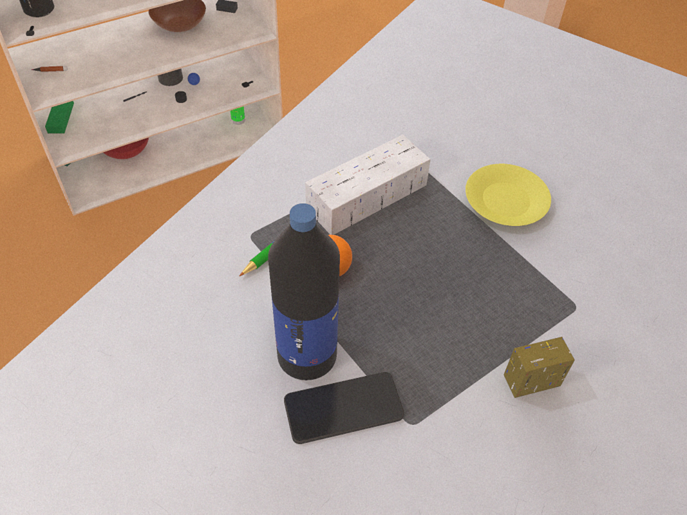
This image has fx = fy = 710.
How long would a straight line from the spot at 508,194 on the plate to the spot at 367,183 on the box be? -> about 26.5 centimetres
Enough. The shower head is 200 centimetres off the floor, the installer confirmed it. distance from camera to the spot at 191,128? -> about 250.5 centimetres
